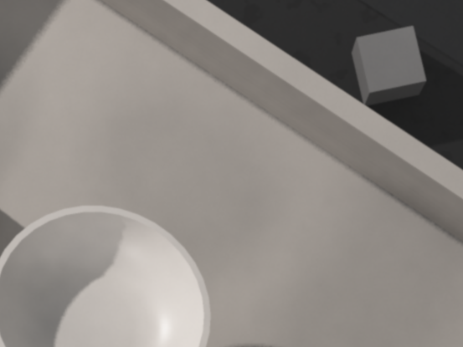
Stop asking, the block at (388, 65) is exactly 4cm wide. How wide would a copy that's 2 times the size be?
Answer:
8cm.
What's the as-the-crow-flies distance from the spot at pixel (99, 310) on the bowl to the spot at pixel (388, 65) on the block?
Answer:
23.6cm.
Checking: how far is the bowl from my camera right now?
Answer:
95cm.
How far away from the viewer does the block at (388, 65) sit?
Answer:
101.3cm.
